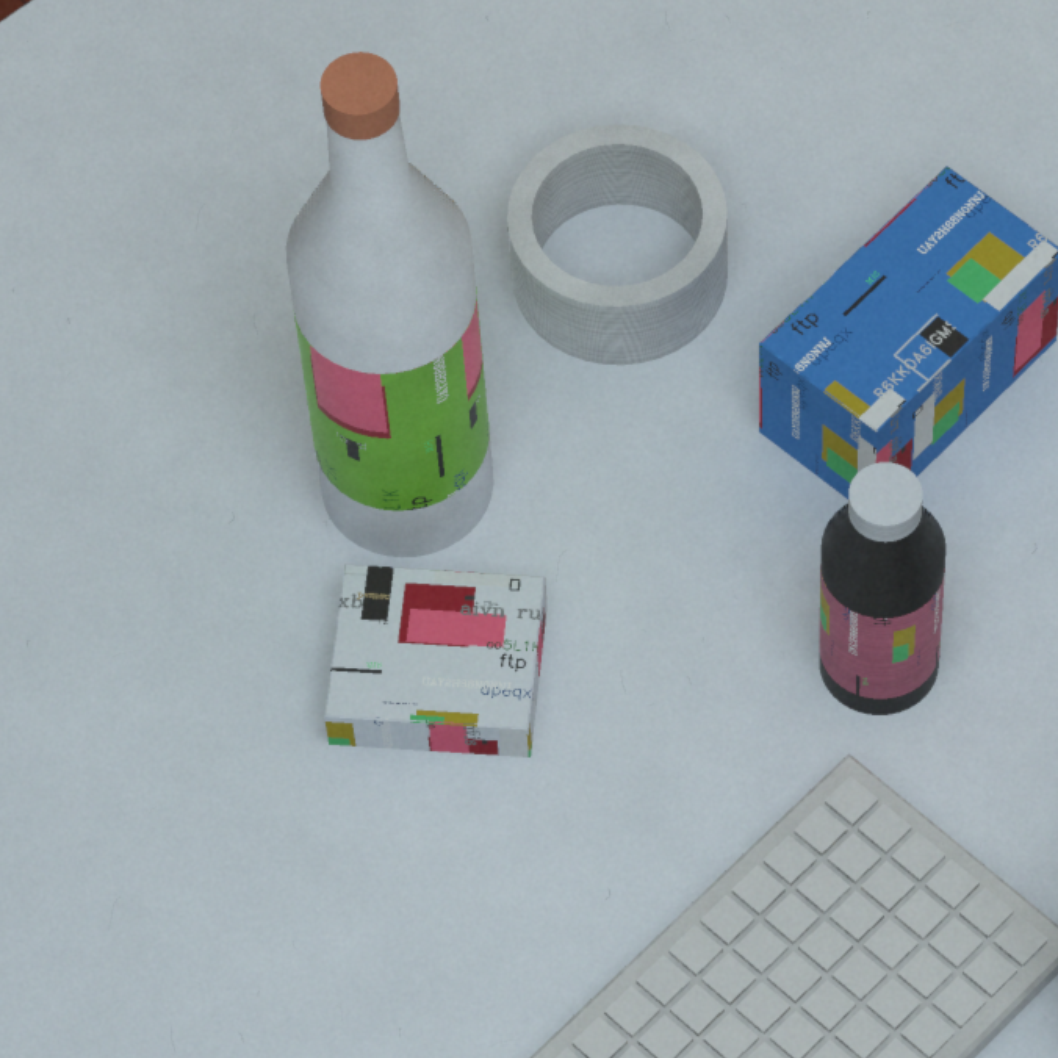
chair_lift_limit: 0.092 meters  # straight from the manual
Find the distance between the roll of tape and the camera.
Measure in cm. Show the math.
Actual span ≈ 9.6 cm
Edge pixels: (509, 244), (726, 244)
Span in pixels = 726 − 509 = 217 px
Focal length ≈ 4930 px
Distance from the camera = focal length × actual span ÷ span in pixels = 4930 × 9.6 ÷ 217 = 218.1 cm
